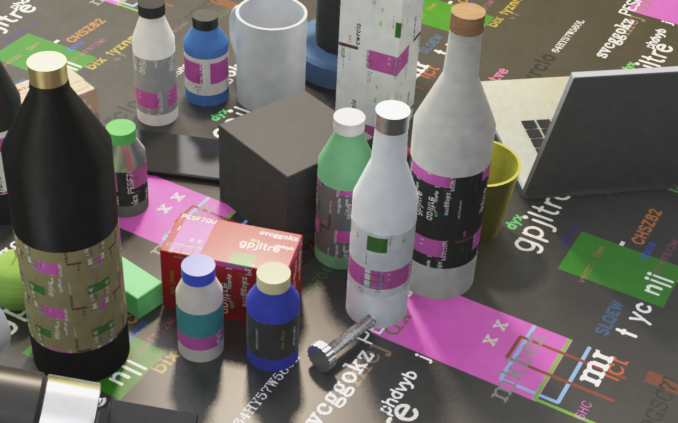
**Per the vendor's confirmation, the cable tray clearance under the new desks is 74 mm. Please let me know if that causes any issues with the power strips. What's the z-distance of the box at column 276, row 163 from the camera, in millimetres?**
1207 mm

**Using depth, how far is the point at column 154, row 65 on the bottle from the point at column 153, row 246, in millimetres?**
234 mm

